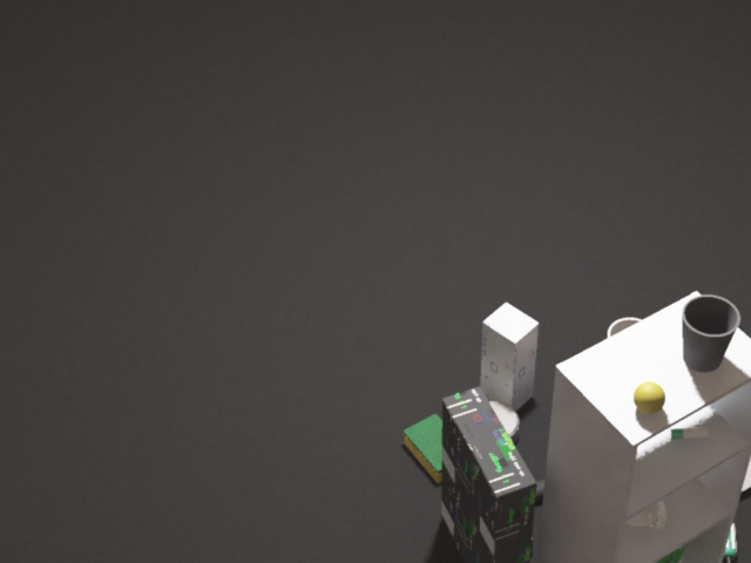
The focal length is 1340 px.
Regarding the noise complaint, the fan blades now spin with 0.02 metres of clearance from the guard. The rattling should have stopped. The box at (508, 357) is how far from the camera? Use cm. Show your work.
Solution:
True size ~ 8.9 cm
Opposite edges: (481, 354), (535, 359)
Size in pixels = sqrt((535 - 481)**2 + (359 - 354)**2) = 54 px
Distance from the camera = focal length * true size / size in pixels = 1340 * 8.9 / 54 = 220.9 cm
